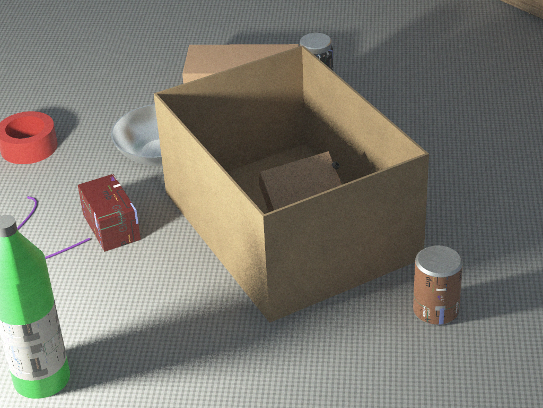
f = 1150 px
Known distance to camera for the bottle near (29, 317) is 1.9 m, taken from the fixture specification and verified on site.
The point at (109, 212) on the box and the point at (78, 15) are 0.98 m apart.
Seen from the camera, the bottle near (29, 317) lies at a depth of 1.9 m.
